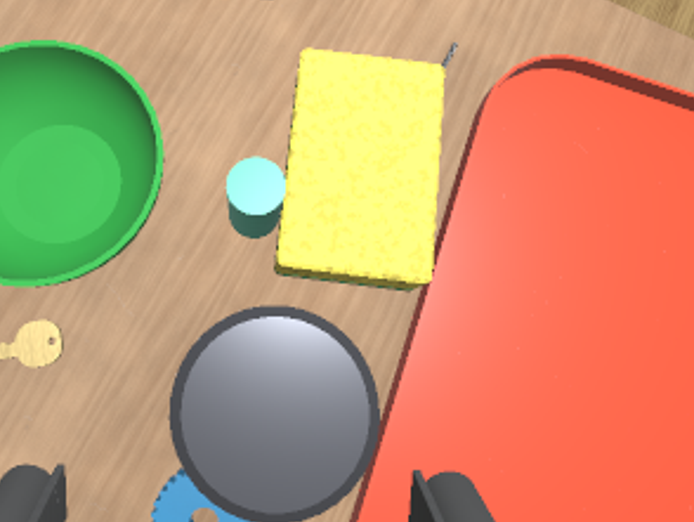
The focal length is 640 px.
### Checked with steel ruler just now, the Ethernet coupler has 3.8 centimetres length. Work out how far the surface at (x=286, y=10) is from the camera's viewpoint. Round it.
35 centimetres

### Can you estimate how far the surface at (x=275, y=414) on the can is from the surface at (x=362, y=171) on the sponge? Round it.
15 centimetres

